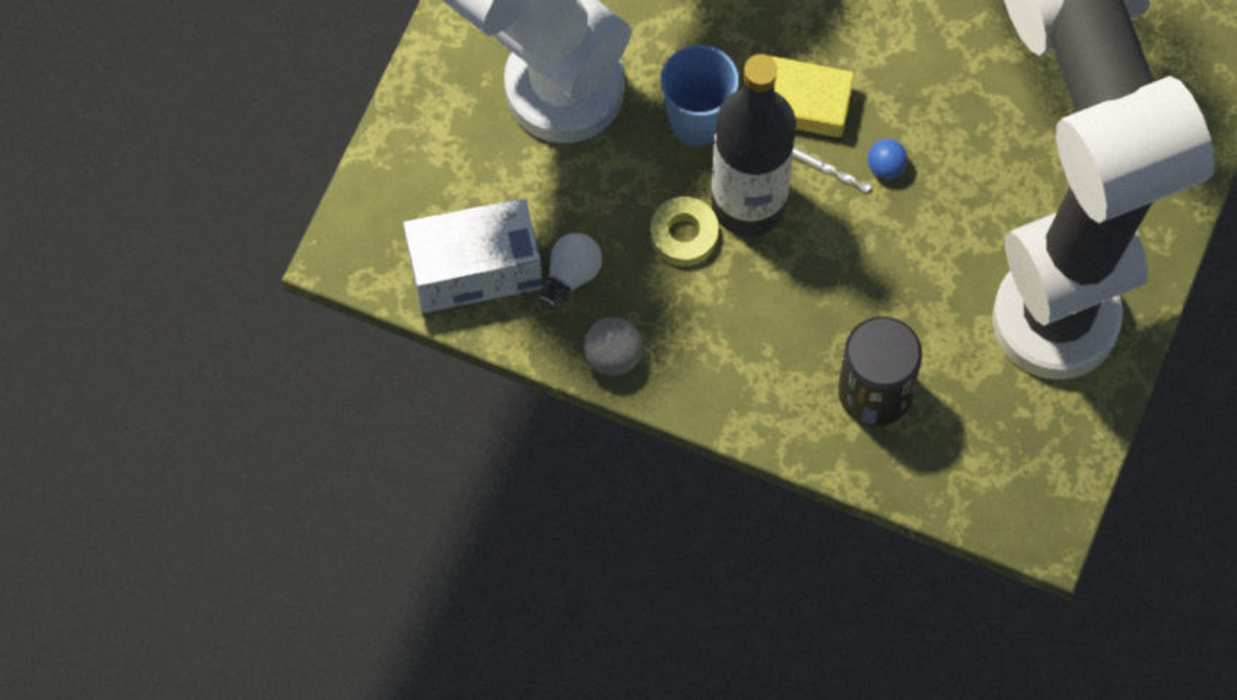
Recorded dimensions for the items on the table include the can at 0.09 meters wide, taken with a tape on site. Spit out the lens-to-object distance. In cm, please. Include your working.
Real size = 9.0 cm (as stated)
Edges: (843, 363), (917, 378)
Size in the image = sqrt((917 - 843)^2 + (378 - 363)^2) = 76 px
Focal length ≈ 3360 px
Distance from the camera = focal length * real size / size in the image = 3360 * 9.0 / 76 = 397.9 cm
